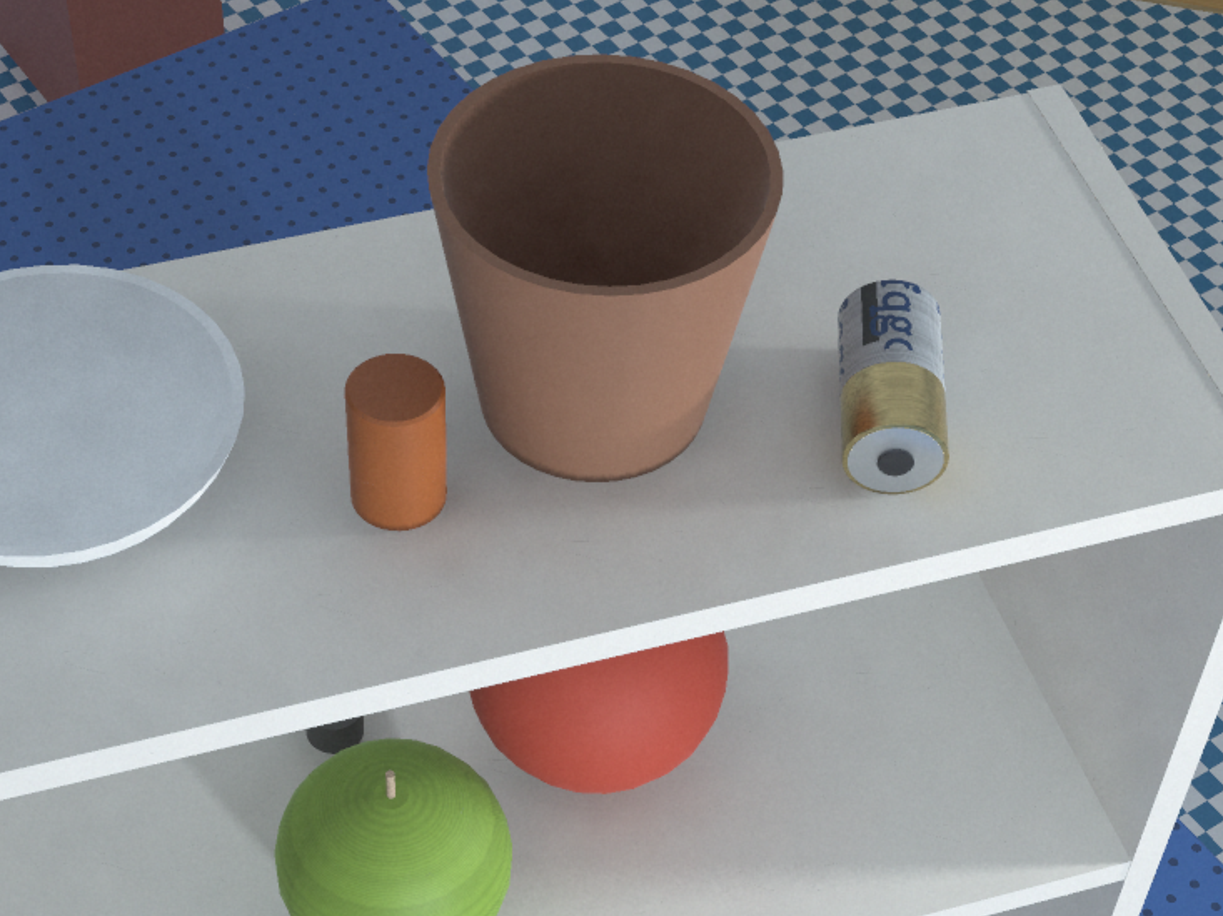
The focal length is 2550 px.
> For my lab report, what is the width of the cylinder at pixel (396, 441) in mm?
That'd be about 23 millimetres.
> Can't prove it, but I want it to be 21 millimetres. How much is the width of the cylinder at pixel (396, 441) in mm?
Something like 23 millimetres.
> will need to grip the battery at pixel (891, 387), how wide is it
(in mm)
I'd put it at 25 millimetres.
